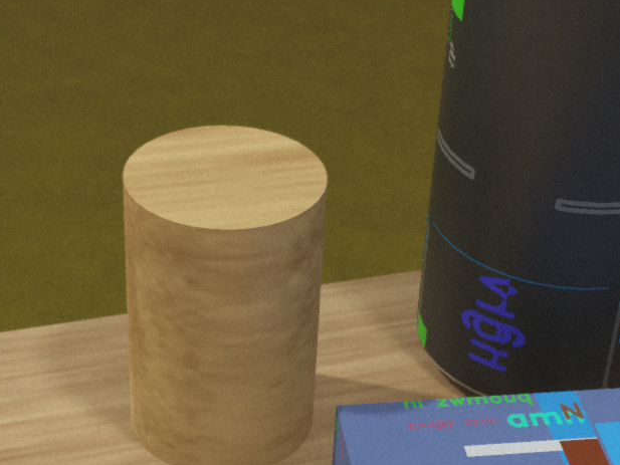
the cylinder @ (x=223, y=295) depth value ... 309 mm.
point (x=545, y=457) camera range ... 304 mm.
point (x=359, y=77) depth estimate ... 2232 mm.
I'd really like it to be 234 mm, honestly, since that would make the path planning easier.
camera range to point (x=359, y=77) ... 2232 mm.
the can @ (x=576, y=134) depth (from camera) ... 314 mm.
